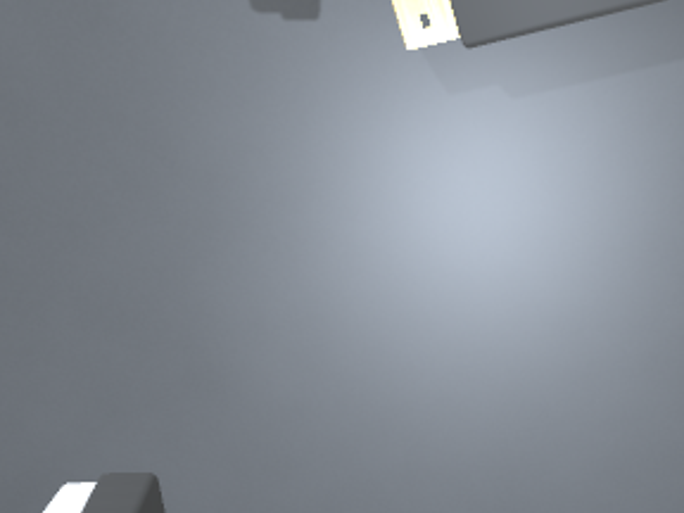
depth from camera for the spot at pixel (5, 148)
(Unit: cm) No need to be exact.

about 19 centimetres

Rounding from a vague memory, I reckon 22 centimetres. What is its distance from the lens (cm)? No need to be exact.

about 19 centimetres

